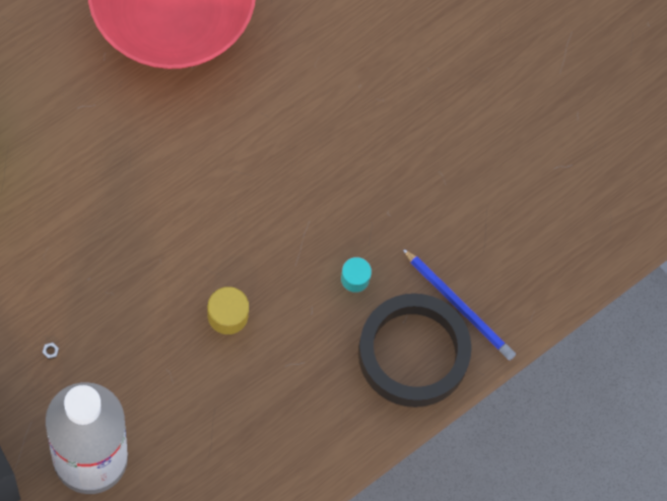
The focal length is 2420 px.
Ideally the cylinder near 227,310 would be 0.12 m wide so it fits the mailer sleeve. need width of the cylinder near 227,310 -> Approx. 0.04 m.
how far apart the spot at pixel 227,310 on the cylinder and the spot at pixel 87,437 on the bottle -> Approx. 0.23 m.
